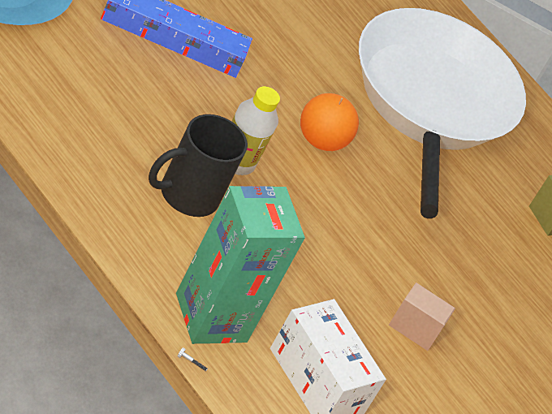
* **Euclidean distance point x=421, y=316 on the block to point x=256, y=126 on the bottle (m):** 0.3
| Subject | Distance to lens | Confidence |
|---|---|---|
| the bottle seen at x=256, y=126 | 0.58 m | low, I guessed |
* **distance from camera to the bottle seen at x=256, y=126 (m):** 2.65
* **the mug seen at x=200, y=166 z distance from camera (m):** 2.57
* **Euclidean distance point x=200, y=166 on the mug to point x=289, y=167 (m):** 0.2
